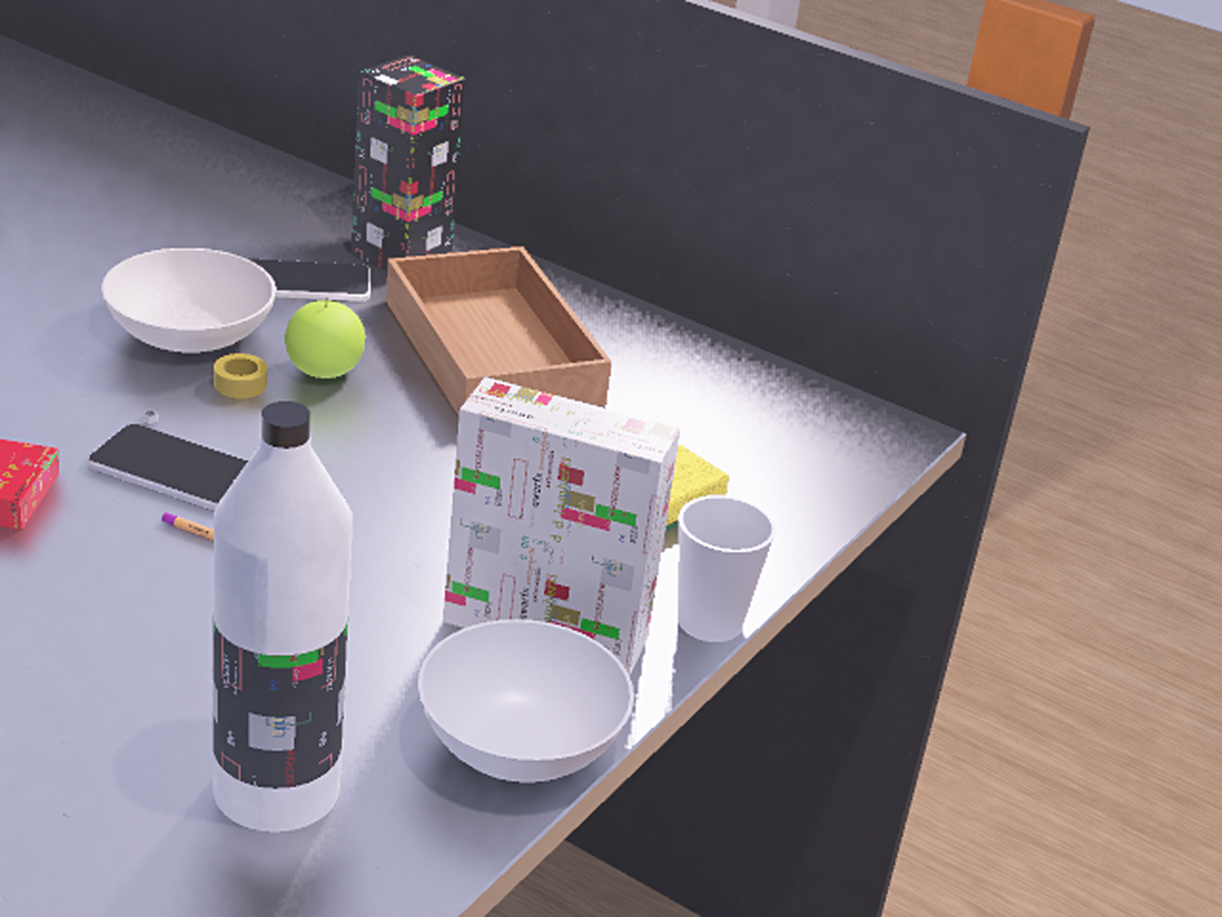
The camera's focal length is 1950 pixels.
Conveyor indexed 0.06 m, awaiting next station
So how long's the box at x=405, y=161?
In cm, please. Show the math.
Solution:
Distance from the camera ≈ 198.5 cm
Edges: (403, 257), (412, 55)
Size in pixels = sqrt((412 - 403)^2 + (257 - 55)^2) = 202 px
Actual size = distance from the camera * size in pixels / focal length = 198.5 * 202 / 1950 = 20.6 cm
